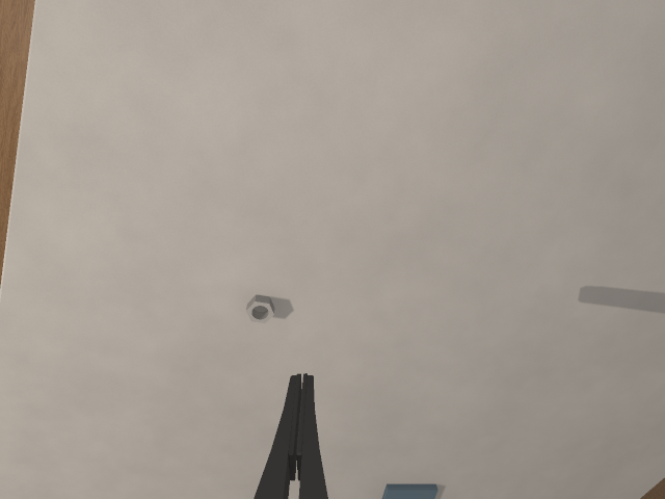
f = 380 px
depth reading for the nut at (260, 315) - 26 centimeters
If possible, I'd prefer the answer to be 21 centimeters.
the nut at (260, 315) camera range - 26 centimeters
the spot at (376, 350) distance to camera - 28 centimeters
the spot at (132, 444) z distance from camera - 30 centimeters
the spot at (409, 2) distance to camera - 19 centimeters
